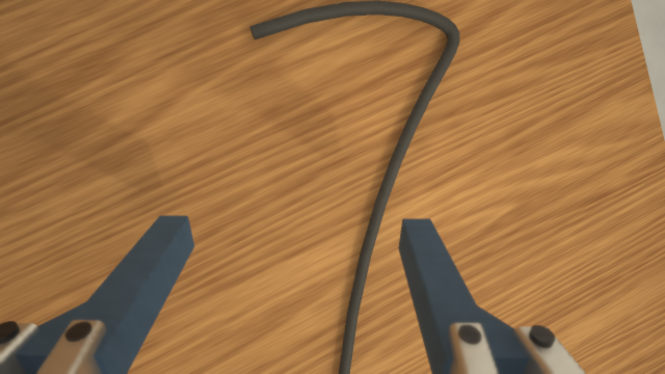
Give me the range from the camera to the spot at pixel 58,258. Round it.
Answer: 0.13 metres.
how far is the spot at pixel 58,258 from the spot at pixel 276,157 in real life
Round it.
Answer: 0.09 metres.
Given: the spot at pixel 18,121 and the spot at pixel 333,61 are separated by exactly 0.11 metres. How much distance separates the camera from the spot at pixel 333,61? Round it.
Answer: 0.14 metres.
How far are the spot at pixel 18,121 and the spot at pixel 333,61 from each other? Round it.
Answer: 0.11 metres.
